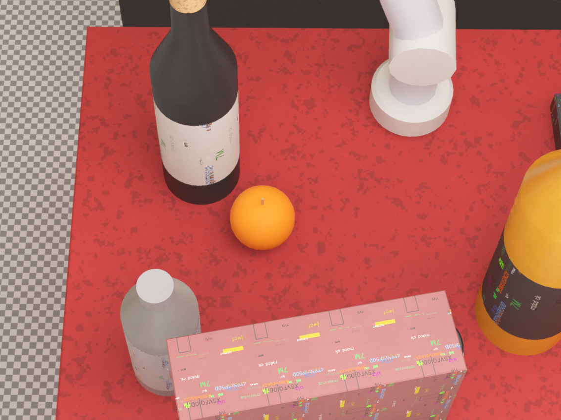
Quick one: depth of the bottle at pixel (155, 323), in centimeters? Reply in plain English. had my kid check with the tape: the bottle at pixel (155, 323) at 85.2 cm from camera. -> It's 85.2 cm away.
